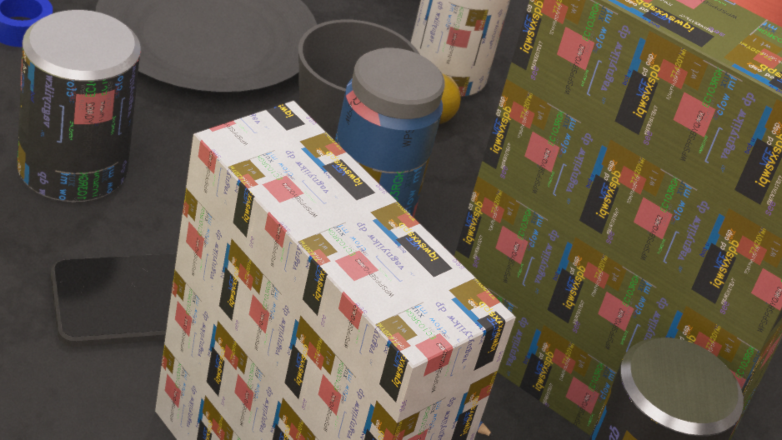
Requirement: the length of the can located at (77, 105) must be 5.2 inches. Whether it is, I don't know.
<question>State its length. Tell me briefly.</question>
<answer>My estimate is 5 inches.</answer>
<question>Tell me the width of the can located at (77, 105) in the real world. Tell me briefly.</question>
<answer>Maybe 2.8 inches.</answer>
